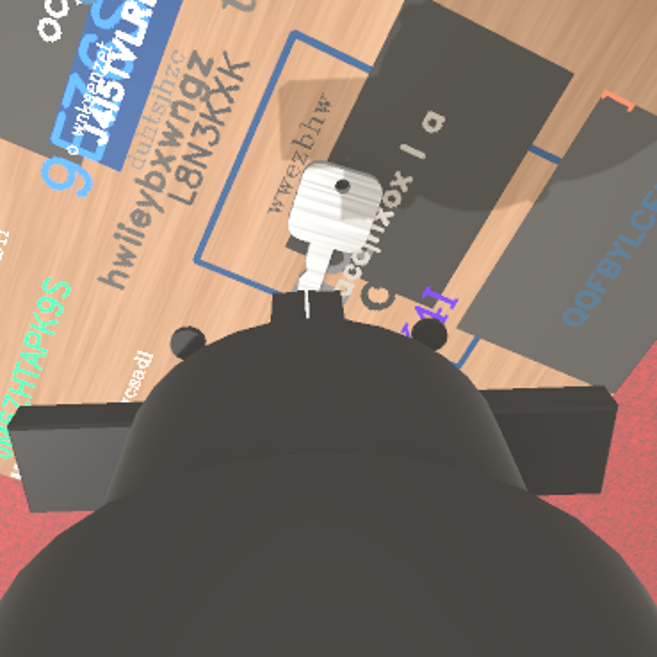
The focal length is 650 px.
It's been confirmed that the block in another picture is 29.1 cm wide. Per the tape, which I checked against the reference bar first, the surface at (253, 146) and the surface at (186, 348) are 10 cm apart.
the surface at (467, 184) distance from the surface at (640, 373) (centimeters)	115.3
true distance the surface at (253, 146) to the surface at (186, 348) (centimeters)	10
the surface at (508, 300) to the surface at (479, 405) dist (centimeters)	12.6
